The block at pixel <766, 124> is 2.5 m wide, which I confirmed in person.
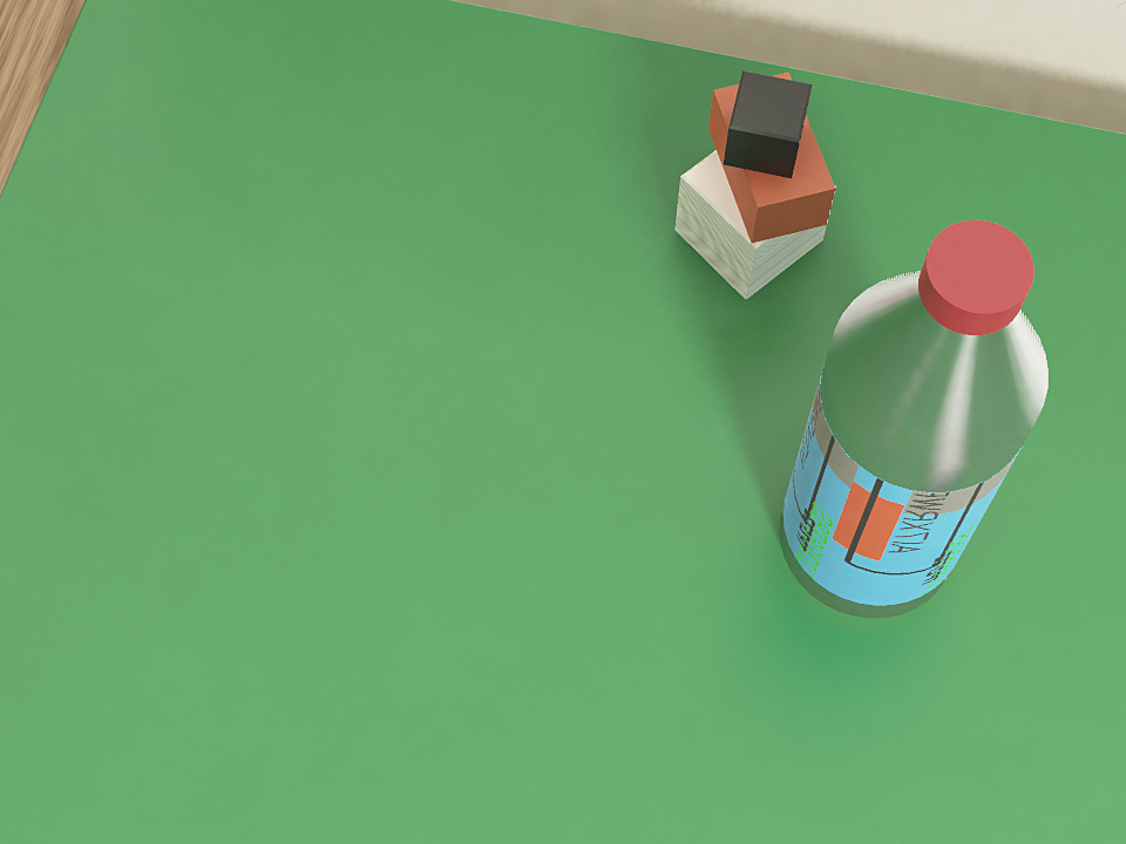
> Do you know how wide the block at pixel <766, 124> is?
I think there's been a mix-up: it looks like 2.5cm, not 2.5 m.
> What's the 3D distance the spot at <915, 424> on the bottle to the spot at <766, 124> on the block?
16.2cm
